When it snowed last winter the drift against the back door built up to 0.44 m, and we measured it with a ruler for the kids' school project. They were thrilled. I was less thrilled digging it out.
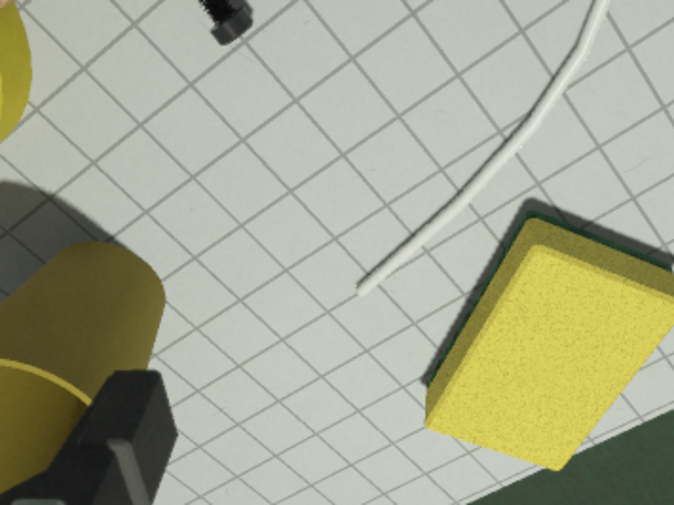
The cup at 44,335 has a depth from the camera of 0.3 m.
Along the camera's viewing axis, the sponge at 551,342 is 0.32 m out.
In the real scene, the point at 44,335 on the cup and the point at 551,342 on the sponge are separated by 0.2 m, point to point.
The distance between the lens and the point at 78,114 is 0.33 m.
